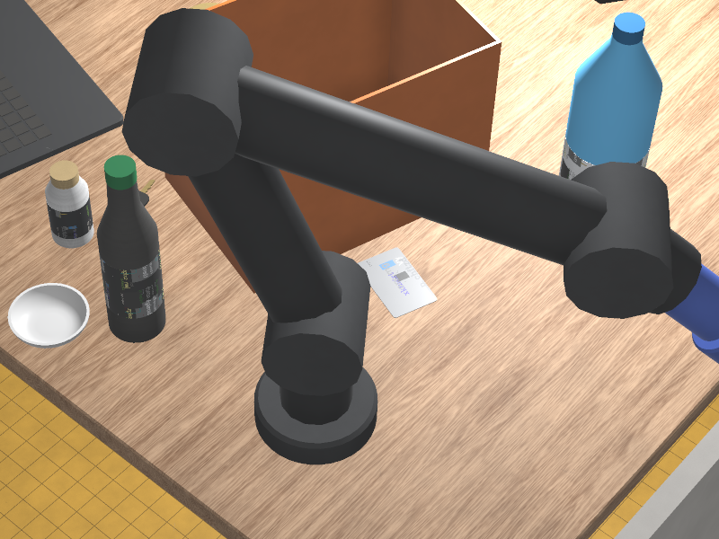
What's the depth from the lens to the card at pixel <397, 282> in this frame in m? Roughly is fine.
1.8m
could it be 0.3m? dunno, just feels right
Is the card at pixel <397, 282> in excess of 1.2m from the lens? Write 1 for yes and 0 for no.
1
